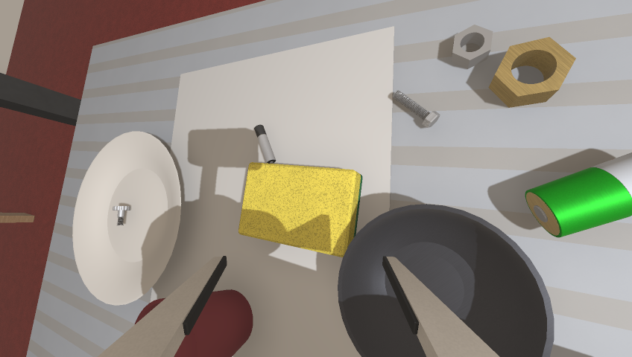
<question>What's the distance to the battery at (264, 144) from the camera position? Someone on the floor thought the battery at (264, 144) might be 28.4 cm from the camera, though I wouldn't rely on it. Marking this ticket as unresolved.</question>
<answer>Its depth is about 26.4 cm.</answer>
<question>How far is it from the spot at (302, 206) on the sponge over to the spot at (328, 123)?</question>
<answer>I'd say 8.8 cm.</answer>
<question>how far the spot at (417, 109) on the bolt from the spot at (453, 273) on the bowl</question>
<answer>Roughly 13.1 cm in a straight line.</answer>
